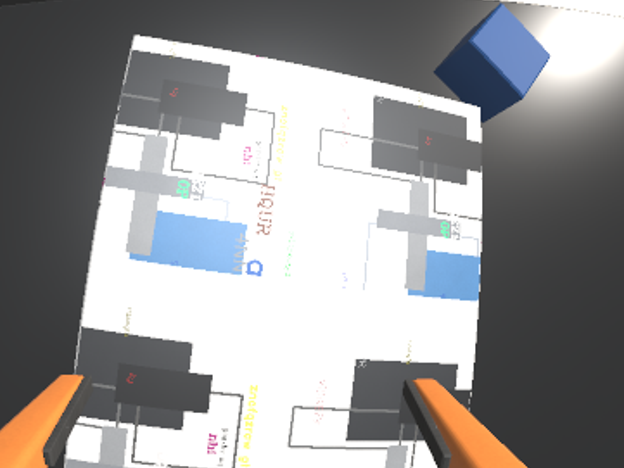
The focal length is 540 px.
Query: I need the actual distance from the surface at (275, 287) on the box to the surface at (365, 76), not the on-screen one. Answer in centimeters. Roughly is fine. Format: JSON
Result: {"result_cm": 17}
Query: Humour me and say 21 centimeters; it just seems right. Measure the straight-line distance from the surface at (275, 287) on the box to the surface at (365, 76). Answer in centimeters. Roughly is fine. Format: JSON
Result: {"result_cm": 17}
